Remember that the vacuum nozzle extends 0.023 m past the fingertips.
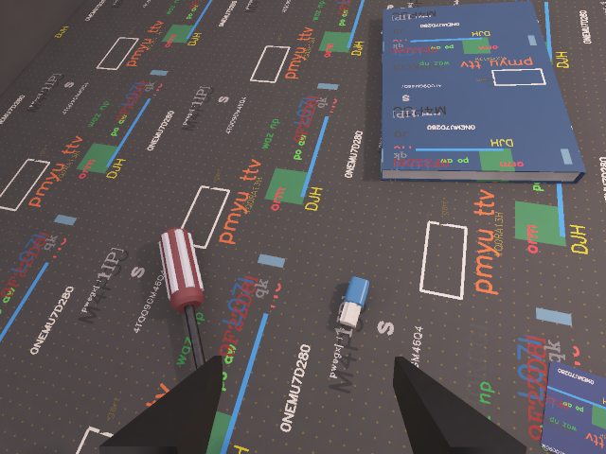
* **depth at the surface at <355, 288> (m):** 0.268
